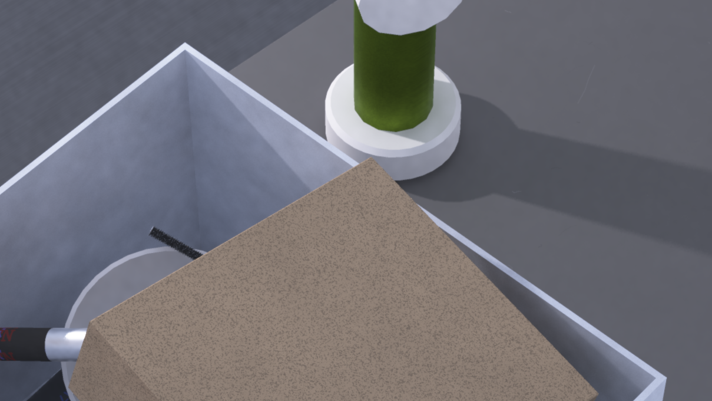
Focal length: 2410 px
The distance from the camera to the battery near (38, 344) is 1.5 metres.
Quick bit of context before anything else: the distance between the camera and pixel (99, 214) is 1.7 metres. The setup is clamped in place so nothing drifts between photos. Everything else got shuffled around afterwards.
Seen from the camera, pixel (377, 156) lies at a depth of 1.87 metres.
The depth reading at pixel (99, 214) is 1.7 metres.
